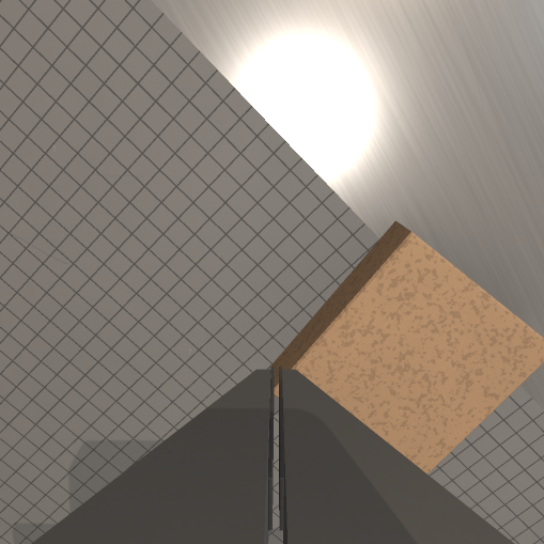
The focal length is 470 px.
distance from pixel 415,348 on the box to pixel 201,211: 98 mm
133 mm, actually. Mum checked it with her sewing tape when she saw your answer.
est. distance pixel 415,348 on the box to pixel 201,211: 133 mm
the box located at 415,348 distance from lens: 239 mm
